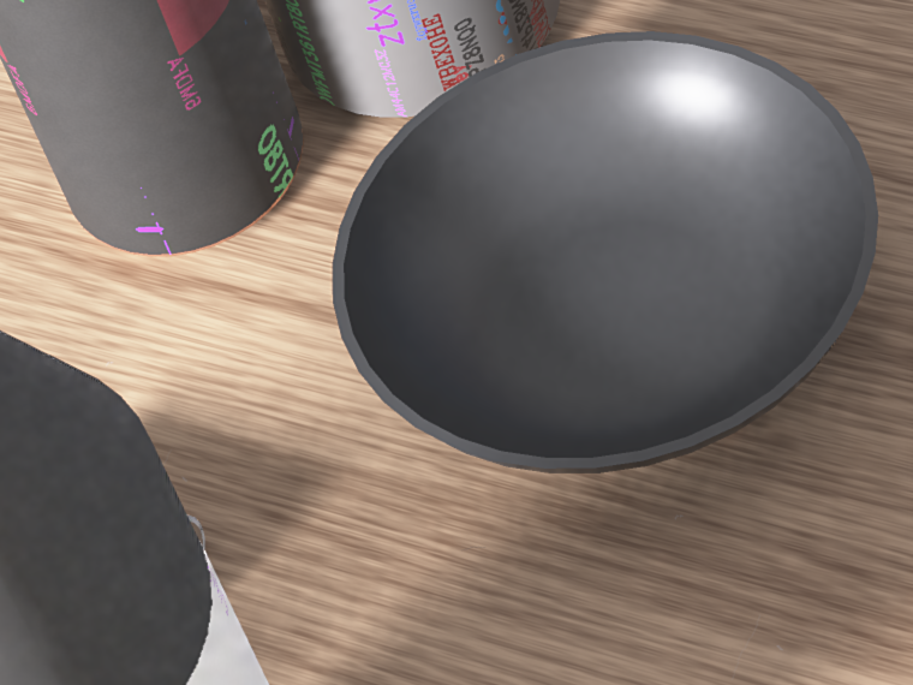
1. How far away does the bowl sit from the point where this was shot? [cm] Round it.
87cm.
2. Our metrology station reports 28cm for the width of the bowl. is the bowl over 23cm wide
yes
